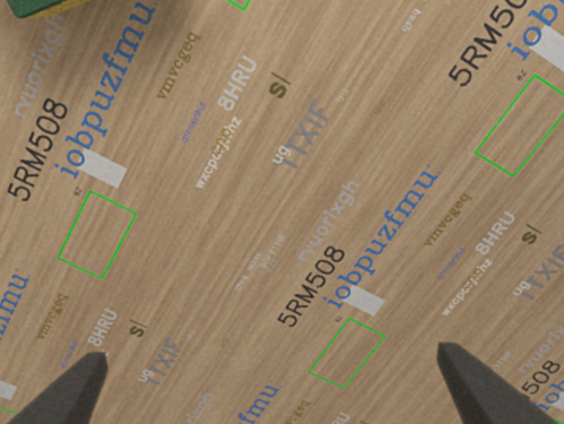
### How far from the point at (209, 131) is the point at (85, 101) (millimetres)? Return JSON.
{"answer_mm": 80}

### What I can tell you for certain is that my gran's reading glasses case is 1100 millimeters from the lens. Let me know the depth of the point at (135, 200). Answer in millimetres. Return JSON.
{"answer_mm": 319}

